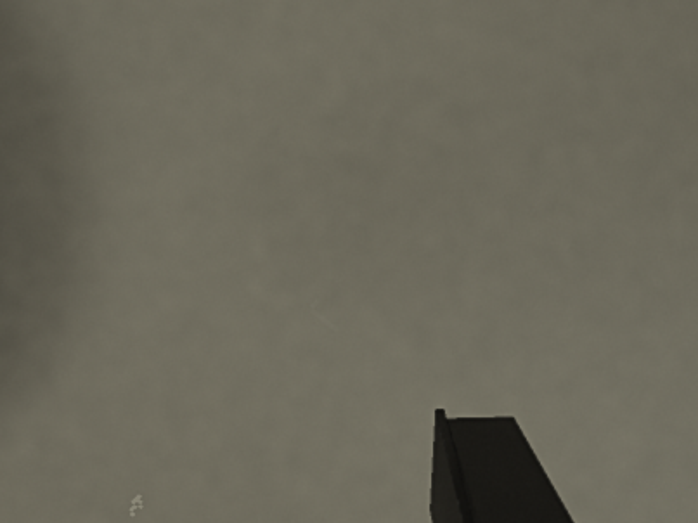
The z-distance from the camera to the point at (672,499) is 6.6 inches.
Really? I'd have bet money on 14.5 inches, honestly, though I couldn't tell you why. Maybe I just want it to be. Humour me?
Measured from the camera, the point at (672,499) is 6.6 inches away.
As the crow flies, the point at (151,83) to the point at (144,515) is 2.9 inches.
